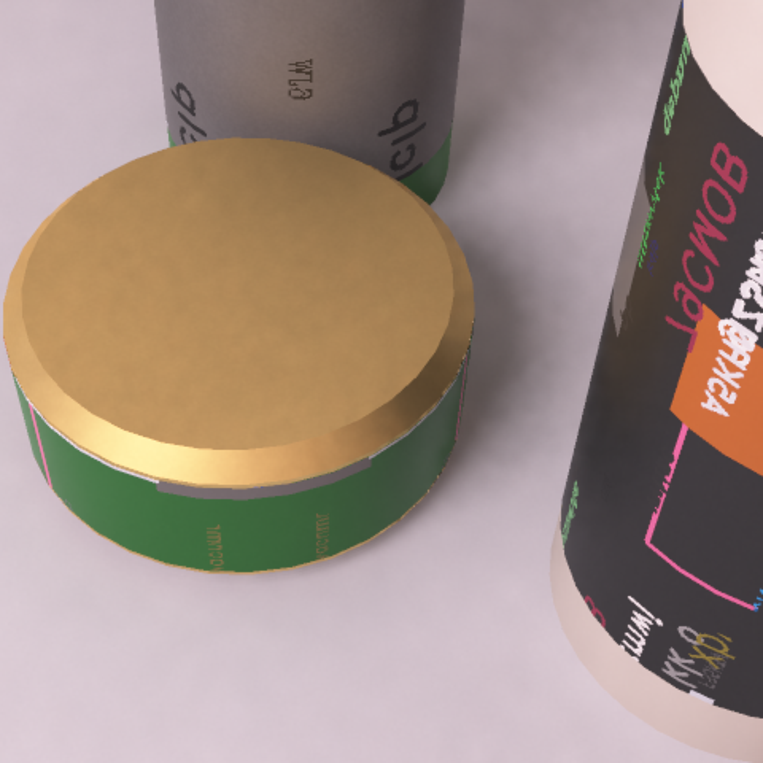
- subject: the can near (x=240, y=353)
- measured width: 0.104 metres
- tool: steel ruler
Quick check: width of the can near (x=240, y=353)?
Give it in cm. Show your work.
Actual span ≈ 10.4 cm (from the question)
Answer: 10.4 cm
